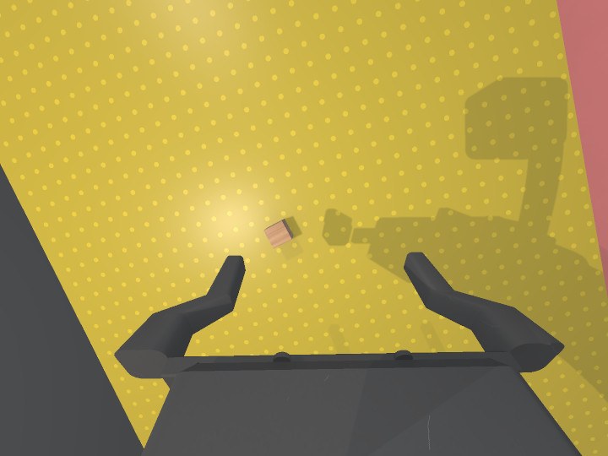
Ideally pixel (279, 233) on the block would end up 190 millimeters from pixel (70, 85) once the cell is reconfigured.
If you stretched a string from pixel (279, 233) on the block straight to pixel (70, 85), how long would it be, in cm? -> Roughly 24.1 cm.
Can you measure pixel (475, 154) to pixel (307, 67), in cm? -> About 17.2 cm.
